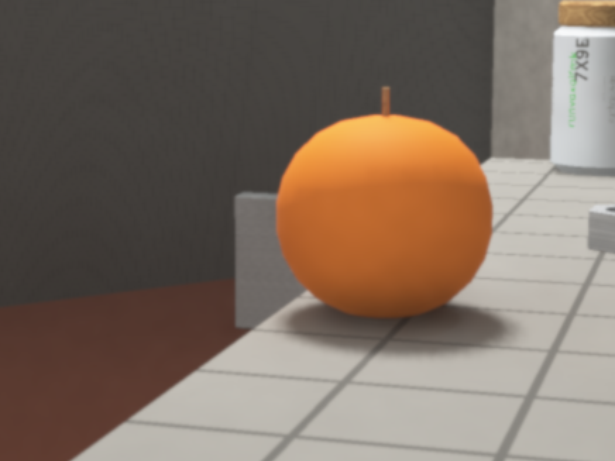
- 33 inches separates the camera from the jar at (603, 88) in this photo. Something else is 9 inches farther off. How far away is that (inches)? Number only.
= 42
